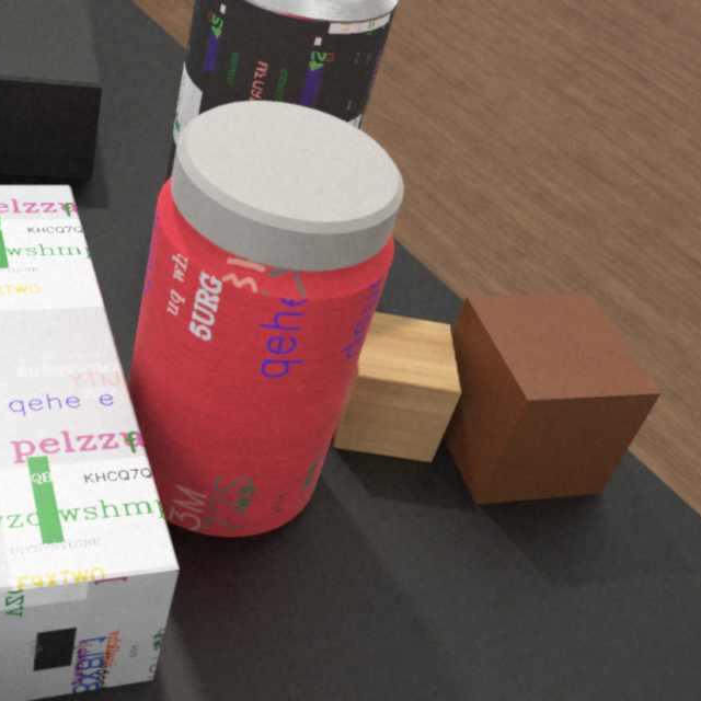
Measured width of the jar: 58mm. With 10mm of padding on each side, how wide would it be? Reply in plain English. That comes to 78mm.
